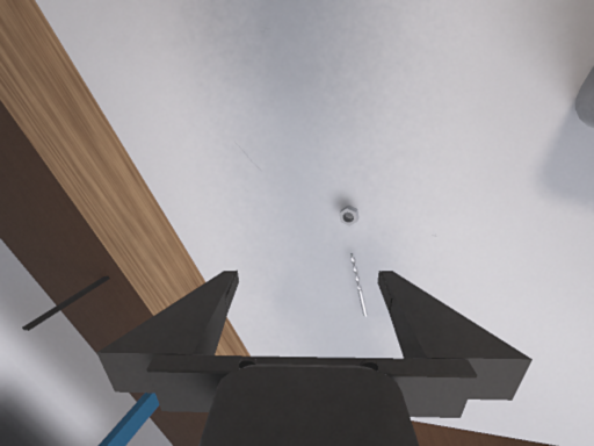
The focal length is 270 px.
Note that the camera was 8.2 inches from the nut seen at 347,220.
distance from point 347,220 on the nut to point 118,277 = 108.9 inches
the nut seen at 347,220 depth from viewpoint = 8.2 inches
